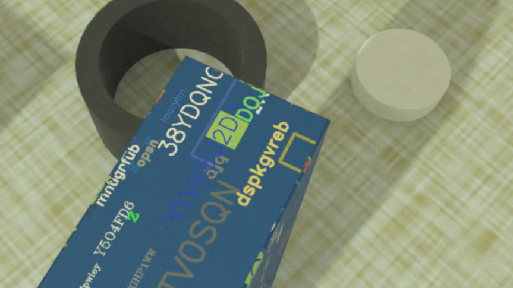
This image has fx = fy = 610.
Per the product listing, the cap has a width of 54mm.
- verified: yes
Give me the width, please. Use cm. 5.4 cm.
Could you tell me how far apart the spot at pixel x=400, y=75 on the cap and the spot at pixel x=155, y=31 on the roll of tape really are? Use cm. About 14.6 cm.
